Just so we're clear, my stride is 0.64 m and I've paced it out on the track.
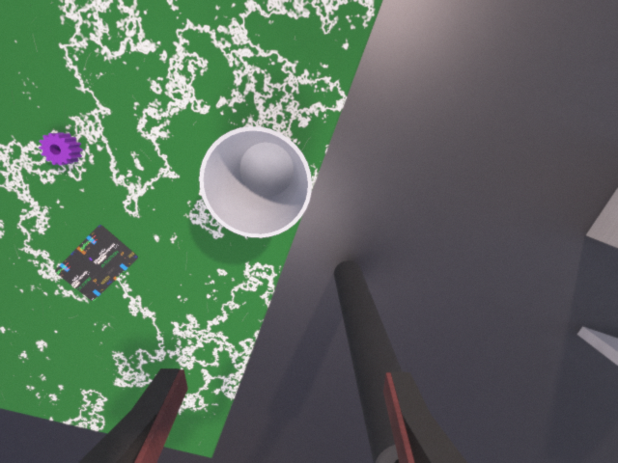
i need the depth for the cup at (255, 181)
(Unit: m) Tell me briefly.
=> It's roughly 0.341 m from the lens.
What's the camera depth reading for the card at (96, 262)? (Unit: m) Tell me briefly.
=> I'd say 0.37 m.
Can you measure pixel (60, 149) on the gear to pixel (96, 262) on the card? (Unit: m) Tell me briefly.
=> Roughly 0.127 m.
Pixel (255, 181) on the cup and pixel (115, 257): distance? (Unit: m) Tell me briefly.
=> Close to 0.185 m.
